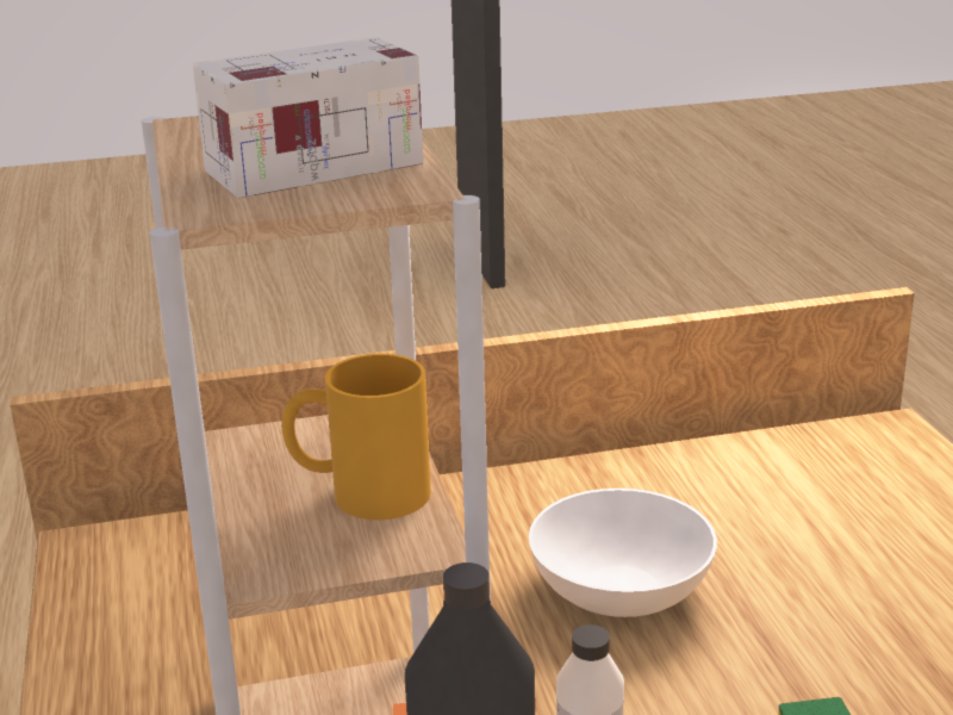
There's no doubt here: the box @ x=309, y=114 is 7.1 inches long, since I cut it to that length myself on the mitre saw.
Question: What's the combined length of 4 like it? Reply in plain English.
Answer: That would be 28.4 inches.

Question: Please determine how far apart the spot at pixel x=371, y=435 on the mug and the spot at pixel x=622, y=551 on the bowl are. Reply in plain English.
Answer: 27 inches

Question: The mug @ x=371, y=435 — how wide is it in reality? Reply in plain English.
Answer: 5.5 inches wide.

